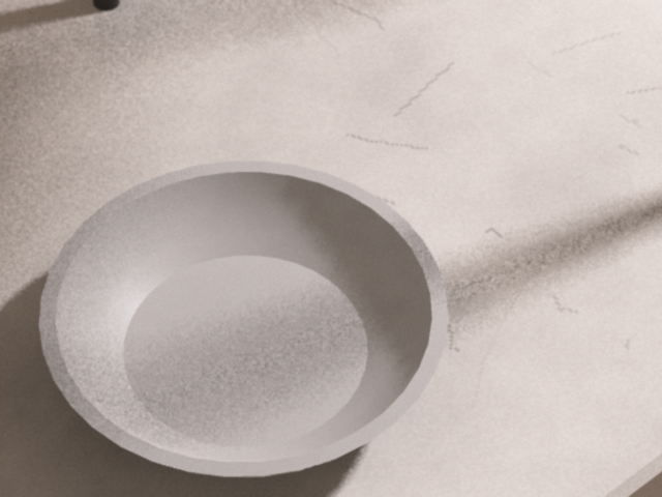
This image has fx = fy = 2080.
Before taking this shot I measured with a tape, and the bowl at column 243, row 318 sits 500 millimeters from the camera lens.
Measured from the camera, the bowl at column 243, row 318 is 500 millimeters away.
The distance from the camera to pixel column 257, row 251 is 513 millimeters.
